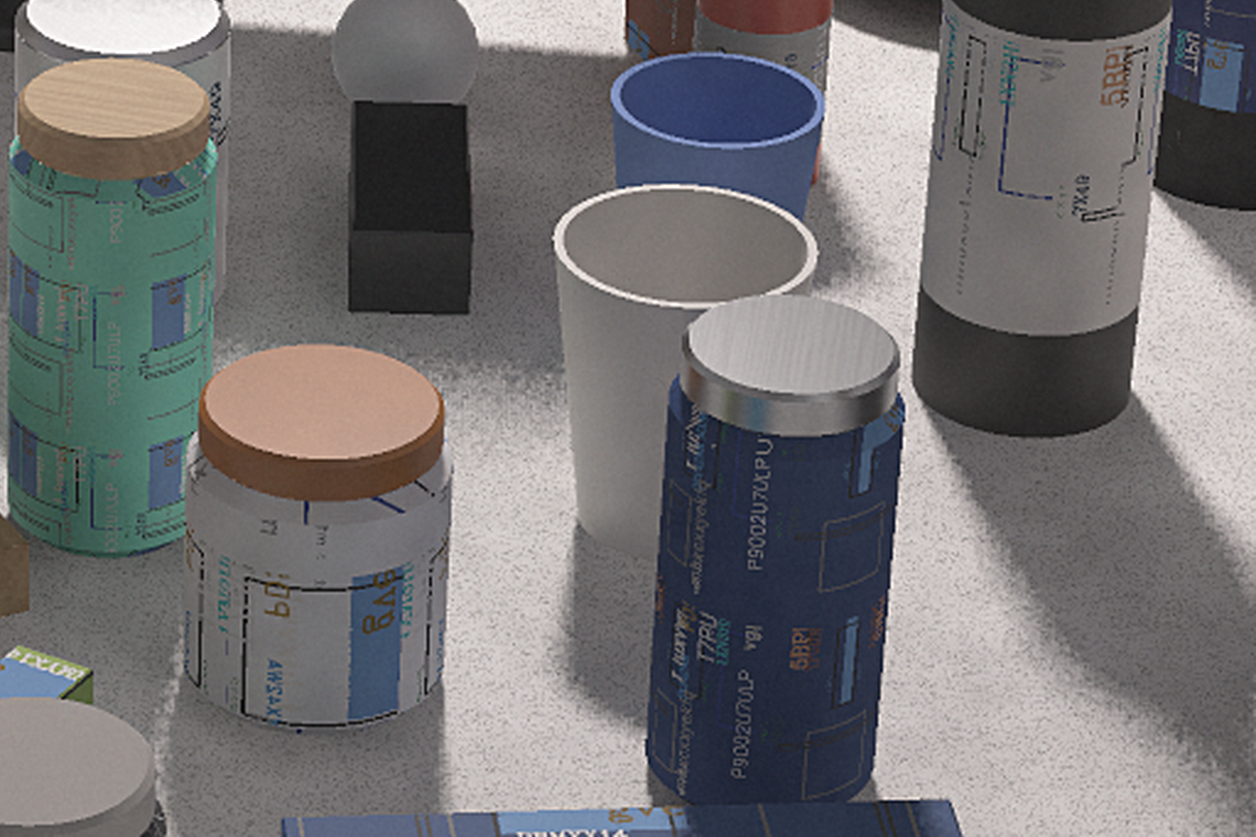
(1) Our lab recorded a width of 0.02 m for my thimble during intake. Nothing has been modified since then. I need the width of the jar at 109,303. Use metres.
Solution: About 0.06 m.
